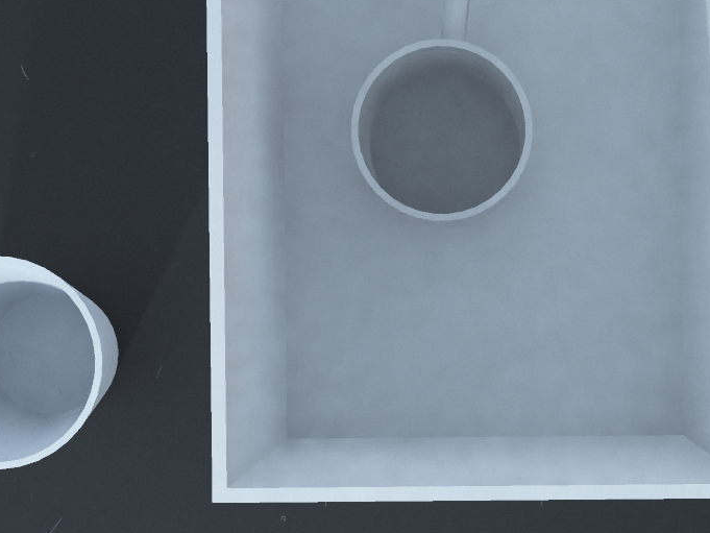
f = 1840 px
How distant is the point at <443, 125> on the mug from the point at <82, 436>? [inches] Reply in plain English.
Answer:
9 in or so.
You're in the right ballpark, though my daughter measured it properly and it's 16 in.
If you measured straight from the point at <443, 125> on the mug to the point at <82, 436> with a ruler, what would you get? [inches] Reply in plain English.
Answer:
It's 16 in.
